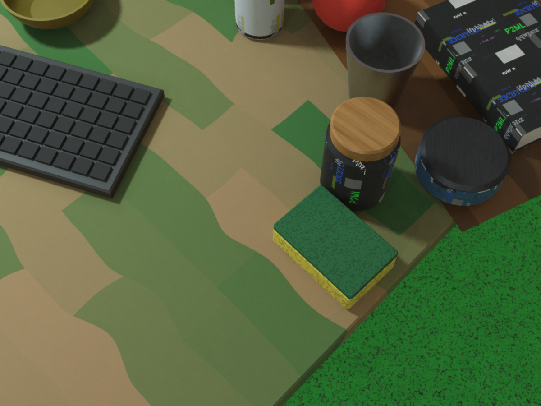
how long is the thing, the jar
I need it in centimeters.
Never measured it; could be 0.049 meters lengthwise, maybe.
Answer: It comes to about 10.3 cm.
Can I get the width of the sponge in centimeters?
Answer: I'd estimate 6.8 cm.
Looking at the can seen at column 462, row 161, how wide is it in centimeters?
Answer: Somewhere near 8.3 cm.
